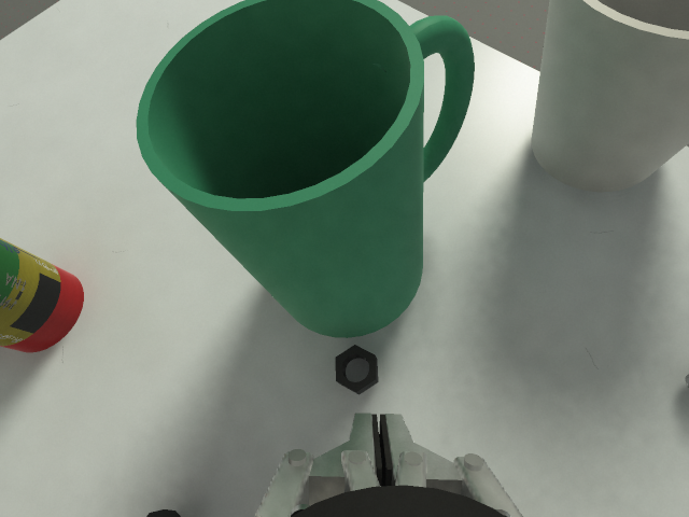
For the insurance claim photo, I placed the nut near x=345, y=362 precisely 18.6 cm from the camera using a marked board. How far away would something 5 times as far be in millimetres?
930
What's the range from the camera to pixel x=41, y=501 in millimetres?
190
